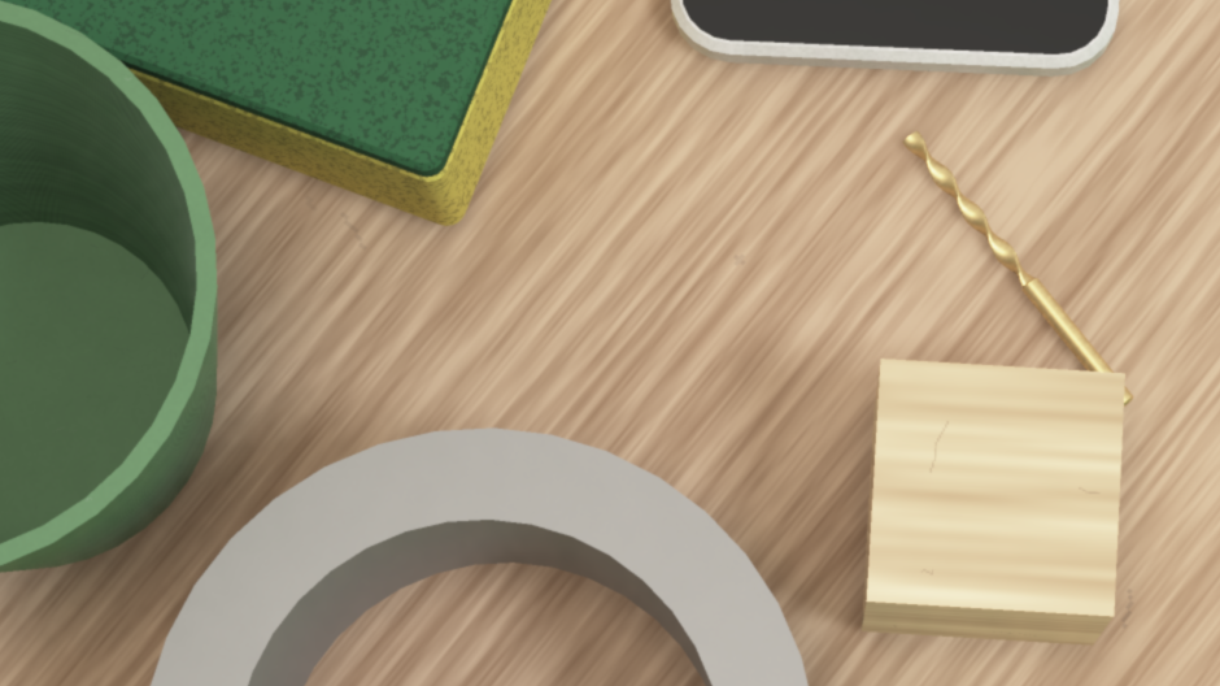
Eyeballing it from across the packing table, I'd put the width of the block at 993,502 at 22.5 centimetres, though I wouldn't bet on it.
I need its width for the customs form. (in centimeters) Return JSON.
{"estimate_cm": 3.9}
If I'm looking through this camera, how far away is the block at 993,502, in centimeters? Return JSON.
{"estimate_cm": 55.7}
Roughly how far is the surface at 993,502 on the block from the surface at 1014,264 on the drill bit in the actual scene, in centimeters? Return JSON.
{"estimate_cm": 6}
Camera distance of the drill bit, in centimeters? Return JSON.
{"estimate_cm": 60}
